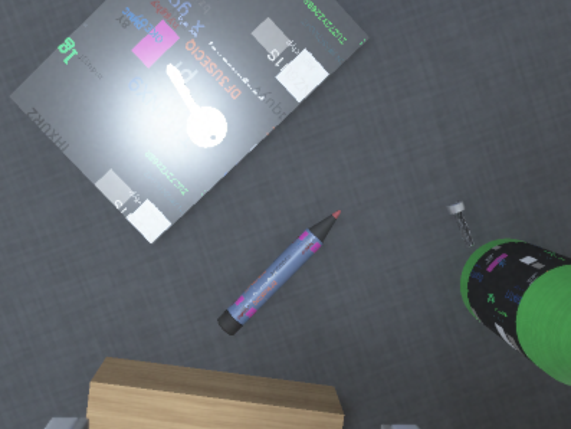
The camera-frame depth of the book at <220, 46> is 0.43 m.
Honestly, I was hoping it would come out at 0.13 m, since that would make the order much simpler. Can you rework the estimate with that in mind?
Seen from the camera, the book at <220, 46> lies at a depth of 0.43 m.
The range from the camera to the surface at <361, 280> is 0.46 m.
